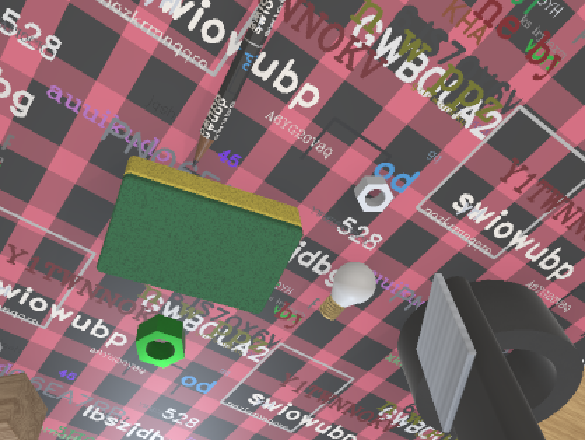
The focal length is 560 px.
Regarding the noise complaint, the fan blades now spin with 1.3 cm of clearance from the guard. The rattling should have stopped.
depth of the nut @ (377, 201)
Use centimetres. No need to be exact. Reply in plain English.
Relative to the camera, the nut @ (377, 201) sits at a depth of 35 cm.

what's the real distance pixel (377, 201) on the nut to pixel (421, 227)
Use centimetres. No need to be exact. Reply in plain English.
Between pixel (377, 201) on the nut and pixel (421, 227), the distance is 4 cm.

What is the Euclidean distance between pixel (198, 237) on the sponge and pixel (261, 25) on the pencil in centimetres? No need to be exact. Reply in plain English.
A string stretched from pixel (198, 237) on the sponge to pixel (261, 25) on the pencil would measure 12 cm.

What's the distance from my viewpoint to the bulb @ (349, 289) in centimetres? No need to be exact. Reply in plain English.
The z-distance from the camera to the bulb @ (349, 289) is 36 cm.

